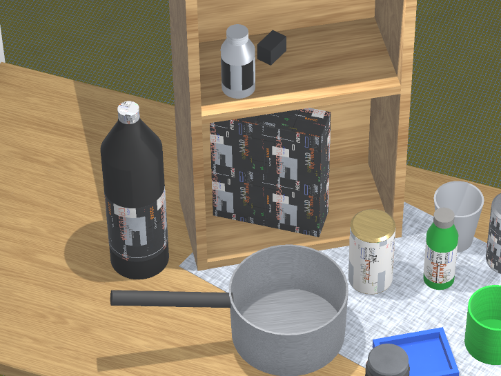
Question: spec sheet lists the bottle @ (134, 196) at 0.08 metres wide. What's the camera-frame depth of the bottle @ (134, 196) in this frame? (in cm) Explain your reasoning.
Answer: Actual size ≈ 8.0 cm (given)
Edge pixels: (104, 193), (164, 187)
Size in the image = sqrt((164 - 104)^2 + (193 - 187)^2) = 60 px
Focal length ≈ 1960 px
Depth = focal length * actual size / size in the image = 1960 * 8.0 / 60 = 261.3 cm
